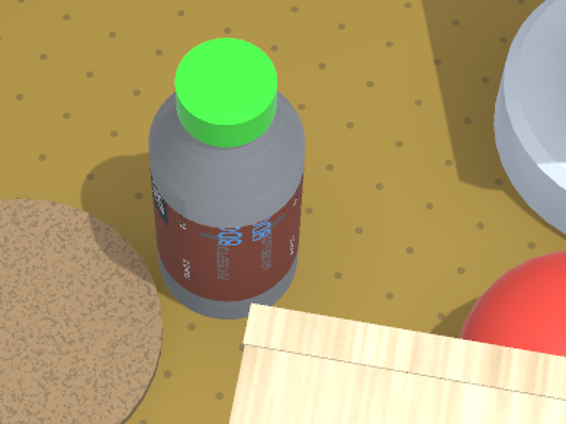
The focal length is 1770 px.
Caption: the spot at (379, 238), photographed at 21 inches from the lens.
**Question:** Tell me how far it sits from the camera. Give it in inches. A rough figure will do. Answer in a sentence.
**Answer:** The camera sees the spot at (379, 238) at a depth of 21 inches.

